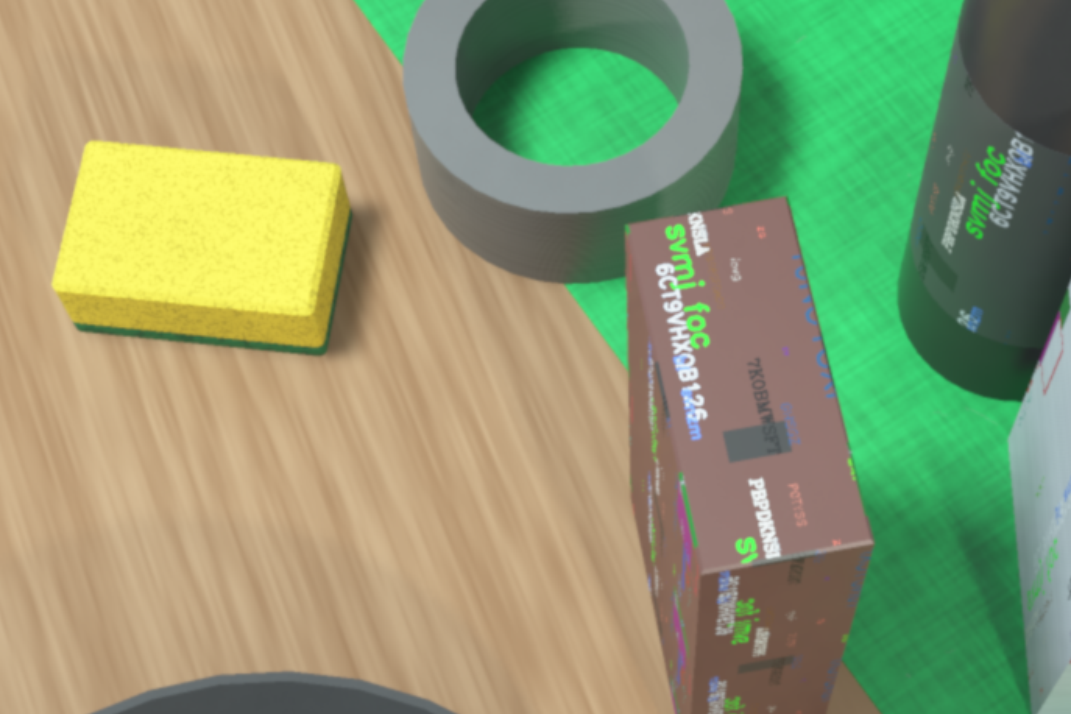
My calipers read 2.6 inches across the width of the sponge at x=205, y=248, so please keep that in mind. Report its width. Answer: 2.6 inches
